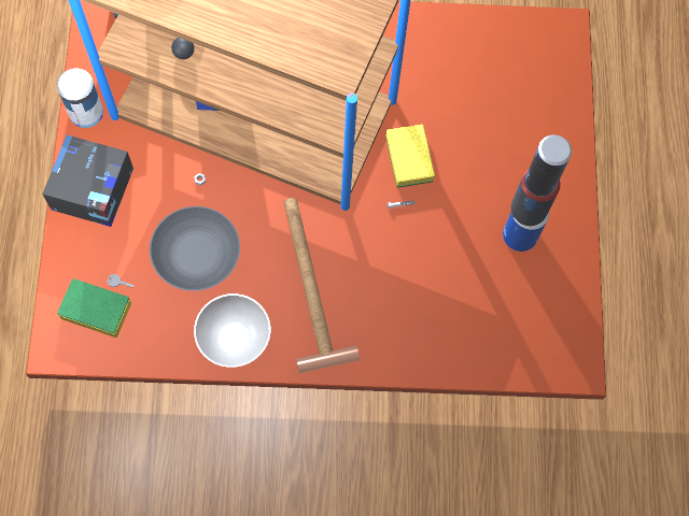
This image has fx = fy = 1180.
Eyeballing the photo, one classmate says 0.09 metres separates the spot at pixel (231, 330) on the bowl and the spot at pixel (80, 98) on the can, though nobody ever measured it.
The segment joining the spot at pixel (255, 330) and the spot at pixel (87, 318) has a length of 0.3 metres.
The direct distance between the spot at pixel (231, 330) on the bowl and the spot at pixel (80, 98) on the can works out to 0.51 metres.
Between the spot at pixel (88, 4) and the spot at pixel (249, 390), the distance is 0.97 metres.
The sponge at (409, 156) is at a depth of 2.23 metres.
